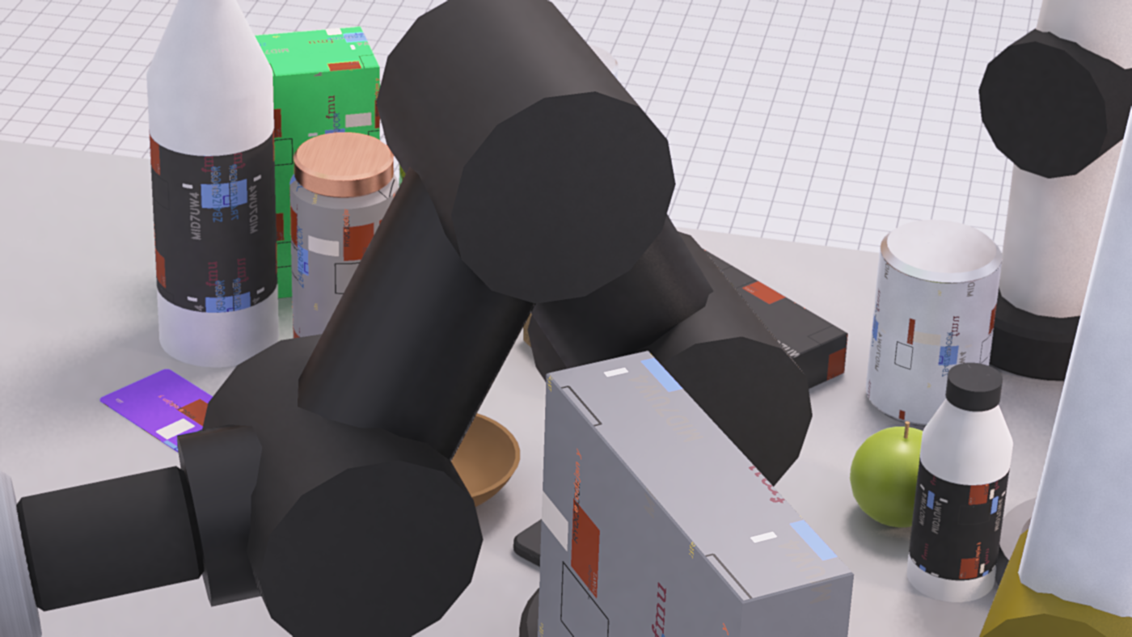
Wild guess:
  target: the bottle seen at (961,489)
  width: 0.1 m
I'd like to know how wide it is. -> 0.05 m
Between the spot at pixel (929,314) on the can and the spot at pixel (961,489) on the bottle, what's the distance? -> It's about 0.18 m.
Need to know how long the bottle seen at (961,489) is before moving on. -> I make the bottle seen at (961,489) about 0.14 m.
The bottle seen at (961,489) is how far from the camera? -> I'd say 1.56 m.
